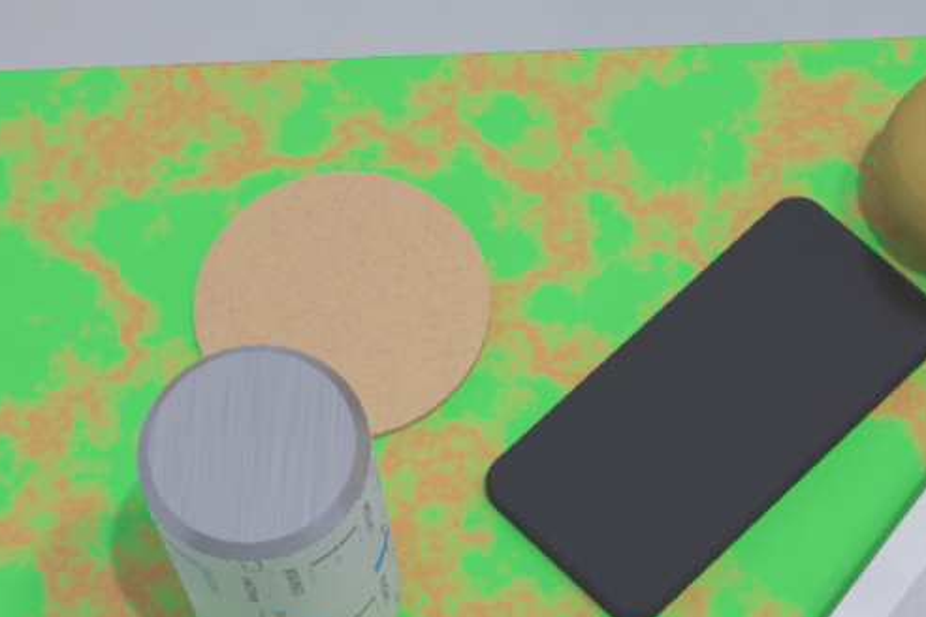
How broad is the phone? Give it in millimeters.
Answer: 74 mm.
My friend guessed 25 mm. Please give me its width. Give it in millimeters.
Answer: 74 mm.
